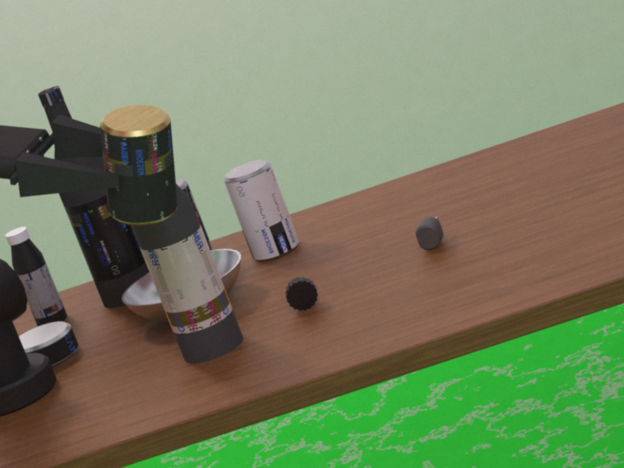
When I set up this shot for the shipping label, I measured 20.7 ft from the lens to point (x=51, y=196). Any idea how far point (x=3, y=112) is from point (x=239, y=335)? I get 10.6 ft.
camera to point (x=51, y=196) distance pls Depth: 20.7 ft.
